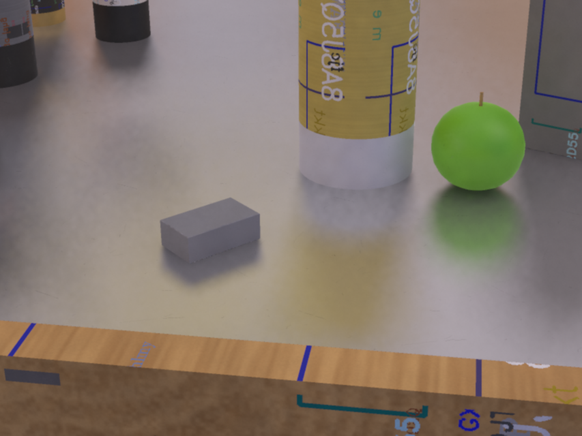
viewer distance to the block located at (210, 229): 67.7cm
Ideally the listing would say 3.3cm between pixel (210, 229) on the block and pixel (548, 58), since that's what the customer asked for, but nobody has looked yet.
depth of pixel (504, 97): 96.1cm
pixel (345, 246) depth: 69.5cm
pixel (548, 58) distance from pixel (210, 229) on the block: 31.2cm
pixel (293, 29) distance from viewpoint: 116.7cm
